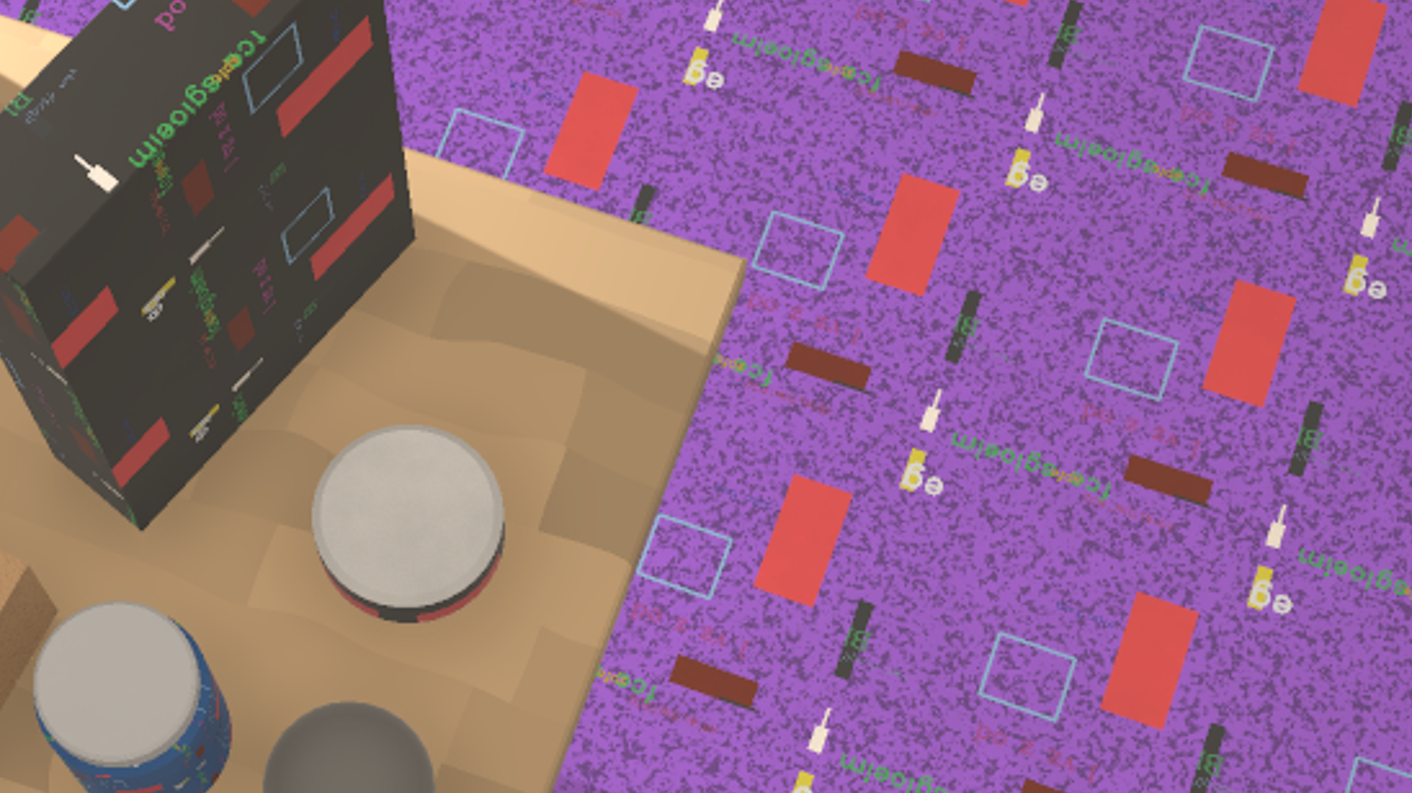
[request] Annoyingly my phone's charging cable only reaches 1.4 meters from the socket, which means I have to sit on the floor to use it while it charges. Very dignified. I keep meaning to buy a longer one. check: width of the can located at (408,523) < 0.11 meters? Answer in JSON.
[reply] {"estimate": true}
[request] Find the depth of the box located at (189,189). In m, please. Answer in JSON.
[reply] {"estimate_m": 1.064}
